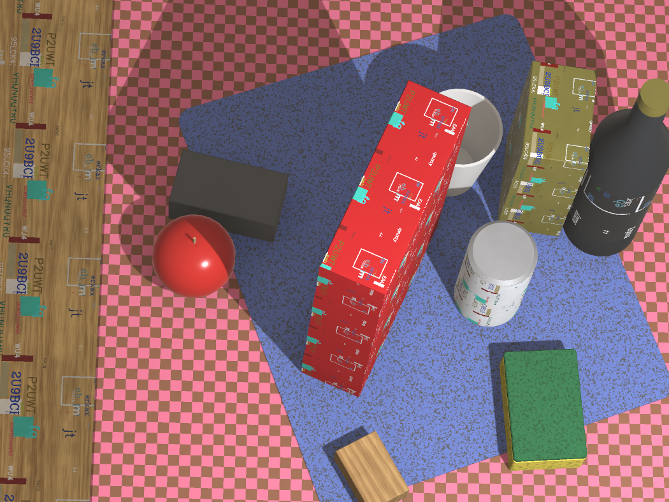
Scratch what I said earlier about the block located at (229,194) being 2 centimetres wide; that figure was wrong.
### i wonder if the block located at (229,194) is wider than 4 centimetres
Yep.

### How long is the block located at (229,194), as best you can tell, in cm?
11 centimetres.

